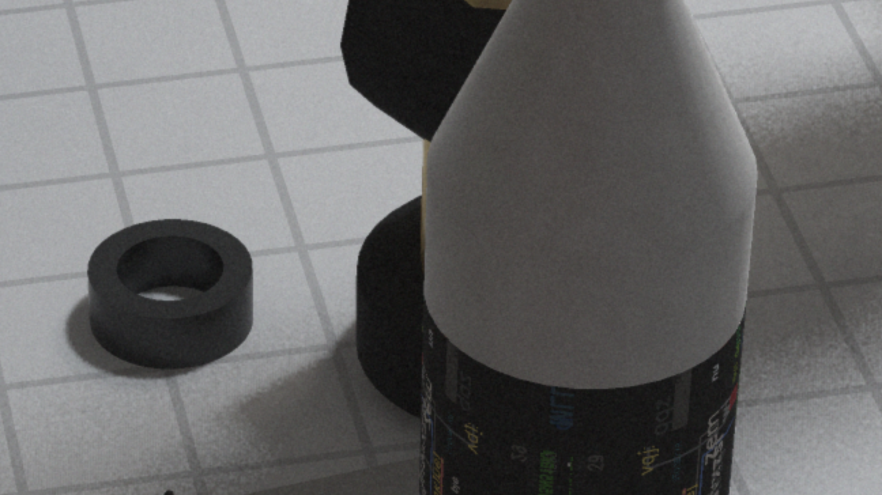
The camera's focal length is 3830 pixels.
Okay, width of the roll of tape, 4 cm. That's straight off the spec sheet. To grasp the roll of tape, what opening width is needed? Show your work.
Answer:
Actual size = 4.0 cm (from the question)
So the width is 4.0 cm.
